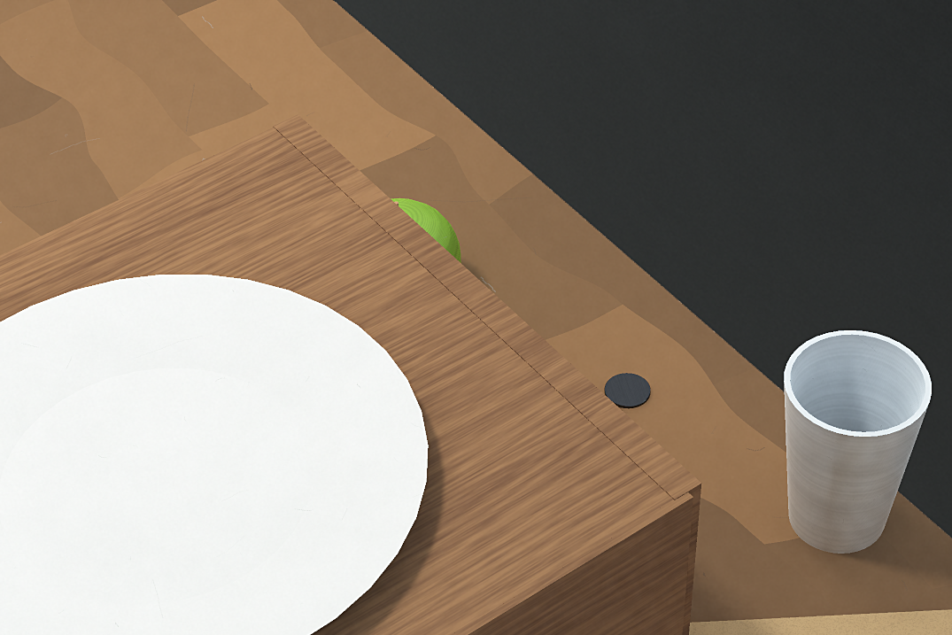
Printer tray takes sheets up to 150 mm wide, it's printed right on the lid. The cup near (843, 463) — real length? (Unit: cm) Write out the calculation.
Depth ≈ 109.2 cm
Edge pixels: (857, 330), (857, 550)
Span in the image = 550 - 330 = 220 px
Focal length ≈ 2170 px
Real span = depth × span in the image / focal length = 109.2 × 220 / 2170 = 11.1 cm
